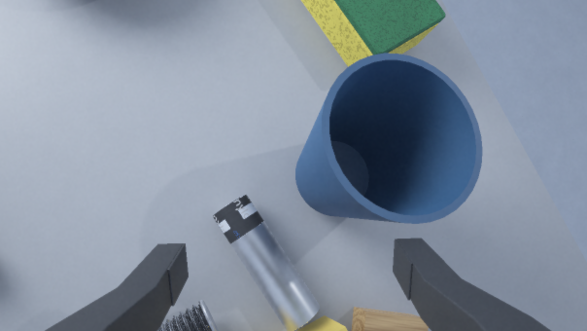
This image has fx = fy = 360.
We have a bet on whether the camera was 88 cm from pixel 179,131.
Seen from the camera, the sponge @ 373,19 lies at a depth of 21 cm.
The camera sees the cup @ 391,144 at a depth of 19 cm.
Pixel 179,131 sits 20 cm from the camera.
